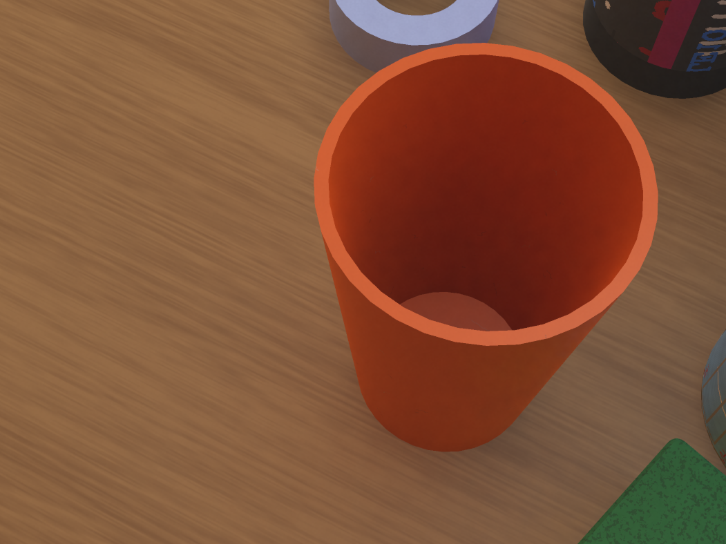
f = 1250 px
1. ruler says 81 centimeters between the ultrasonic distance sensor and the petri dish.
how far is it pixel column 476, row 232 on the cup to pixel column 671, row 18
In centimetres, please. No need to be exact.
About 9 centimeters.
